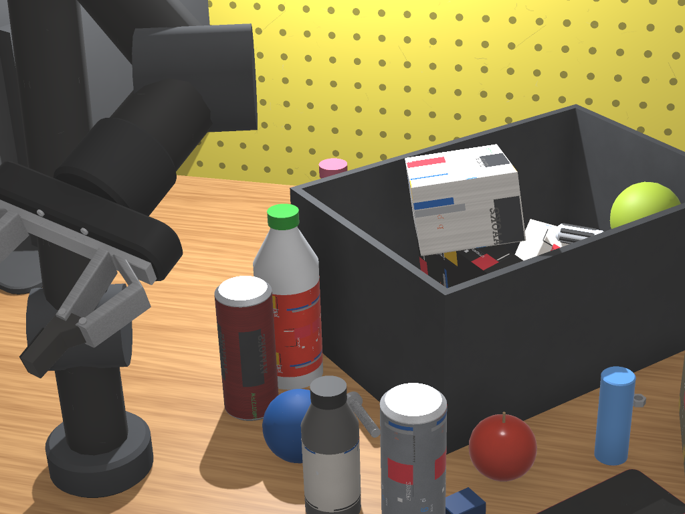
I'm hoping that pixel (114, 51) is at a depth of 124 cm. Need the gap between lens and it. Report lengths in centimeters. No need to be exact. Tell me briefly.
Somewhere near 151 cm.
